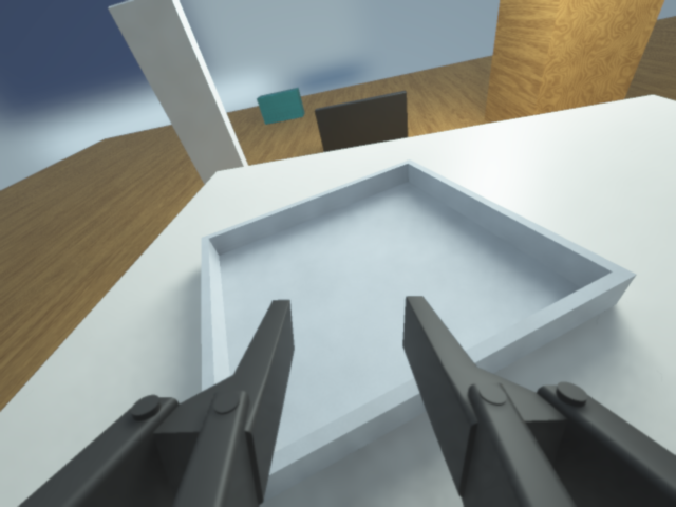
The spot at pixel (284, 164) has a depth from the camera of 39.5 cm.
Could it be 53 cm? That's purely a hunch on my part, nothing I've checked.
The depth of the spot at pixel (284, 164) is 39.5 cm.
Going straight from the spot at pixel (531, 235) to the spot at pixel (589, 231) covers 5.4 cm.
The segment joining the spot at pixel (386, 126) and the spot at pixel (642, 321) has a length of 194.6 cm.
